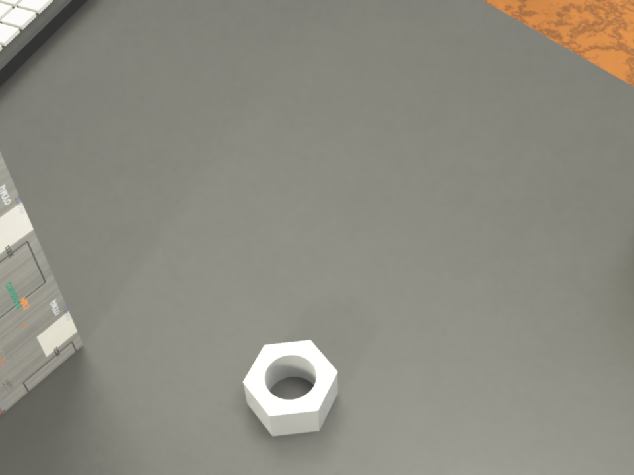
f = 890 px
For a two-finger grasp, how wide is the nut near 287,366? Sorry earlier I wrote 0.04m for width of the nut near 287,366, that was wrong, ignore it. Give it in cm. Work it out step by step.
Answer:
Depth ≈ 41.7 cm
Endpoints: (245, 393), (337, 383)
Span in the image = √((337 - 245)² + (393 - 383)²) = 93 px
Physical span = depth × span in the image / focal length = 41.7 × 93 / 890 = 4.4 cm
